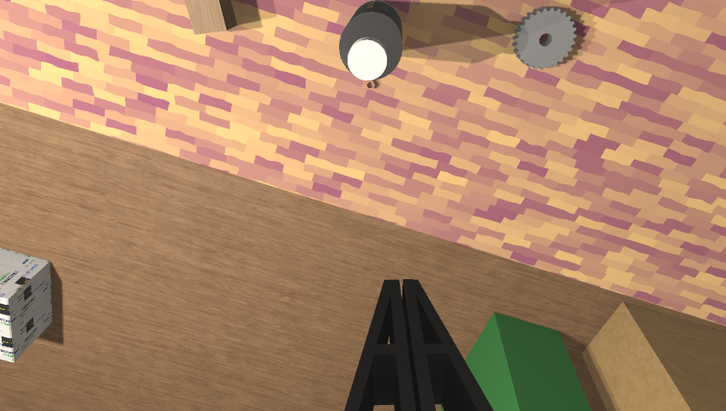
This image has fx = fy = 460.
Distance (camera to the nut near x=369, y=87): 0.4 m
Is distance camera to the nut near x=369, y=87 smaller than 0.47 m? yep
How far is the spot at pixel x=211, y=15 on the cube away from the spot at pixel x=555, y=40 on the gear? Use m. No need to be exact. I get 0.27 m.
